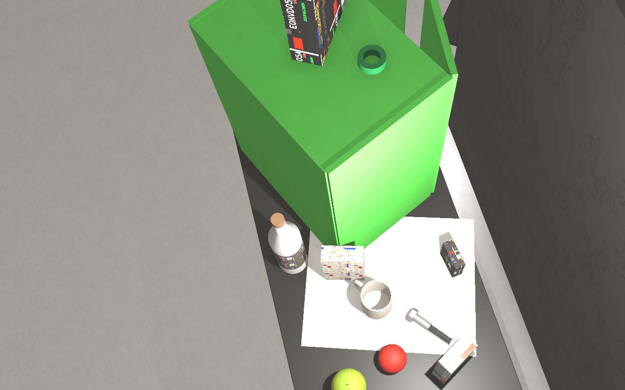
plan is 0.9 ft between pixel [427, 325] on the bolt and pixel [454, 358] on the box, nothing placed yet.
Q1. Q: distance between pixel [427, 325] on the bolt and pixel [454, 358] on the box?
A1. 0.6 ft.

